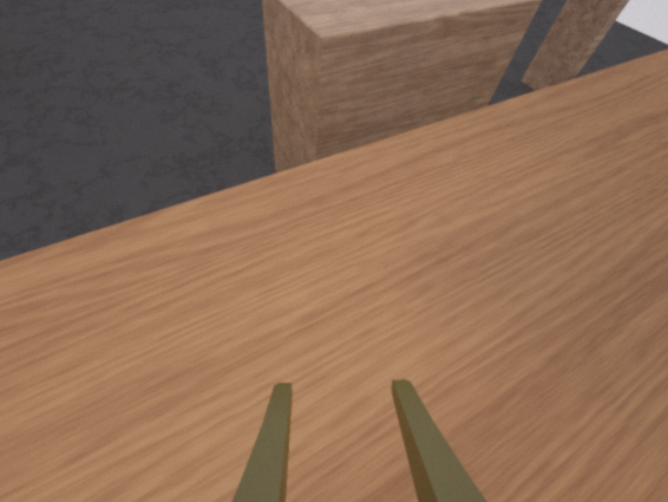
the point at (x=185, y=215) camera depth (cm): 23
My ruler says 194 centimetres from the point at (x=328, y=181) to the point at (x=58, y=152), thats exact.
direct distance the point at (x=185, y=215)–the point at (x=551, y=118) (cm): 38
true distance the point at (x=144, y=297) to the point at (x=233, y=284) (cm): 5
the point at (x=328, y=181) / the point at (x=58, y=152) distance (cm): 194
